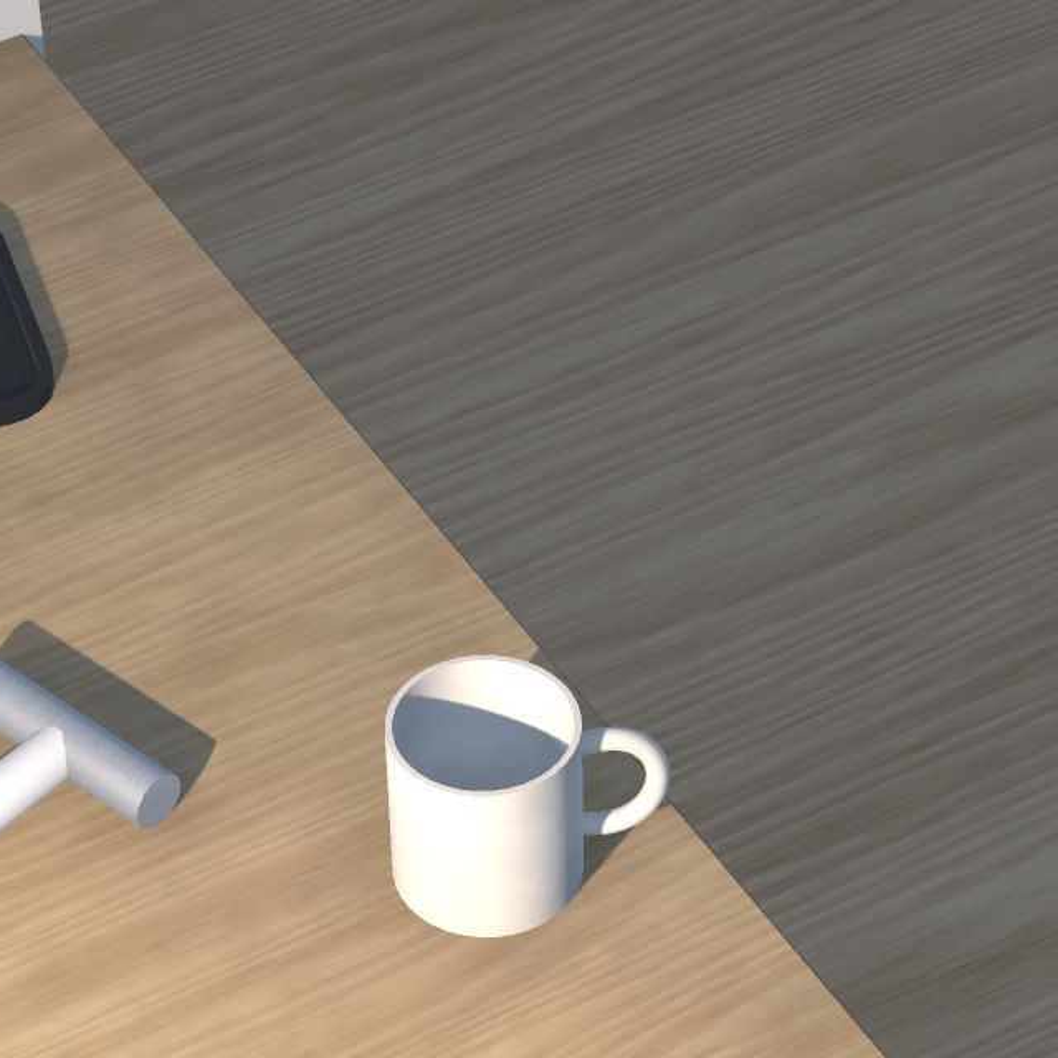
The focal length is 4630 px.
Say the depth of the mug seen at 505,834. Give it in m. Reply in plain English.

It's roughly 1.89 m from the lens.

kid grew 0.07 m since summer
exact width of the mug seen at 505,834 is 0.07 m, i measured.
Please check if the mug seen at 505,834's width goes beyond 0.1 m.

no

